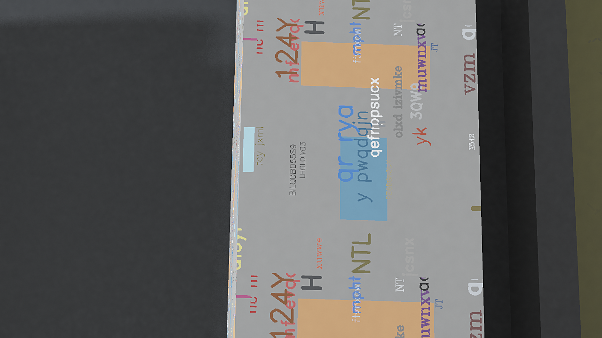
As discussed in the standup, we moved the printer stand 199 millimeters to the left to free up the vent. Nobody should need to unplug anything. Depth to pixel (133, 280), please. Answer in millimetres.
658 millimeters.
